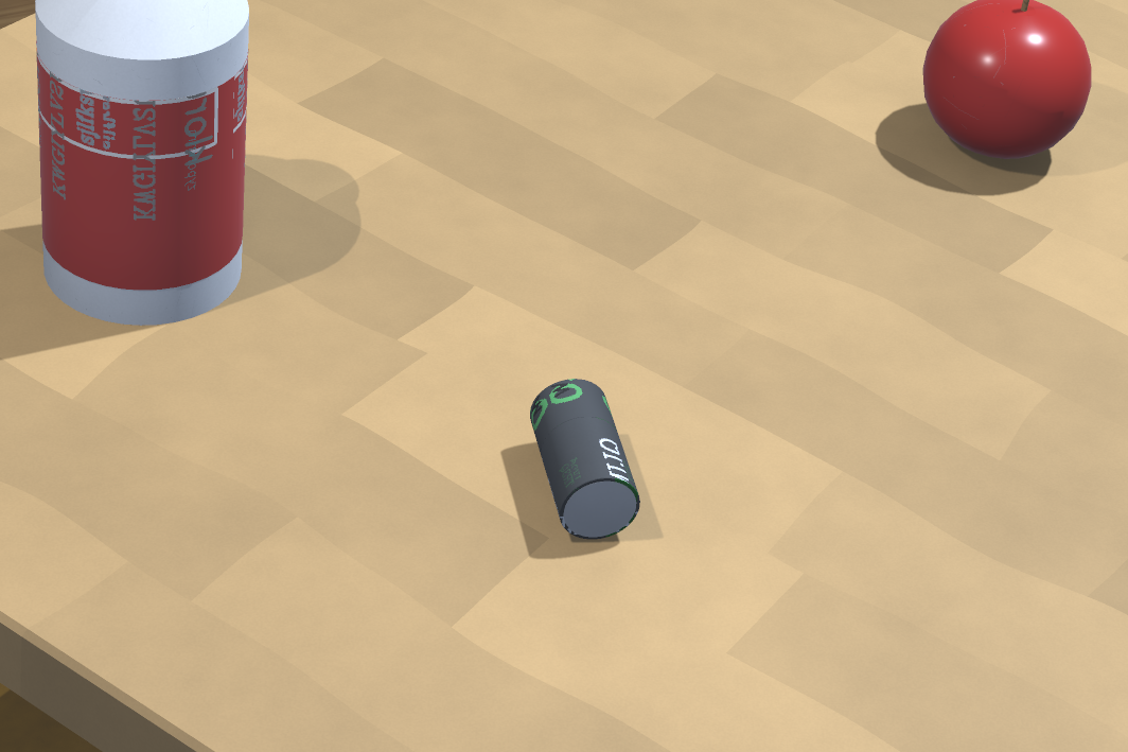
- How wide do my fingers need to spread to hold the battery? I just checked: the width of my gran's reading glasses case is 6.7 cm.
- 2.5 cm
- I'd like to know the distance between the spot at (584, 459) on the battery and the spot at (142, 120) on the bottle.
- 17.9 cm
